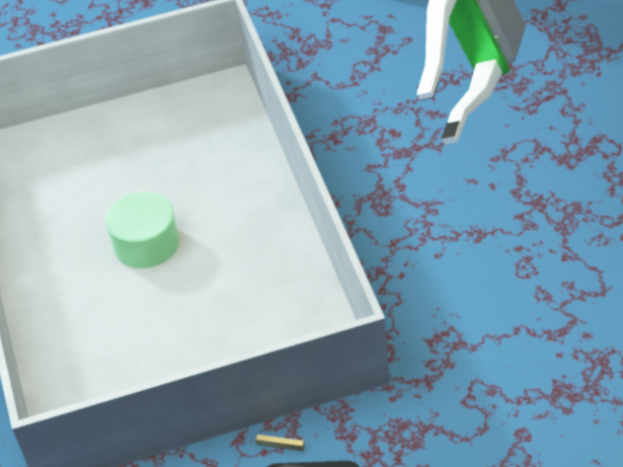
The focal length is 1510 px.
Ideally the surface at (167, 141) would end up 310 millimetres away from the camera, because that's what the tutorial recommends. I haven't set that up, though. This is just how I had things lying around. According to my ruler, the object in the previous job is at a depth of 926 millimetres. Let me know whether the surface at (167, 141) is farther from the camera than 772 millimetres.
Yes.
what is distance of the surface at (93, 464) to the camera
~1049 millimetres.
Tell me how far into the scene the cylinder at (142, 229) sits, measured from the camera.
~1163 millimetres.
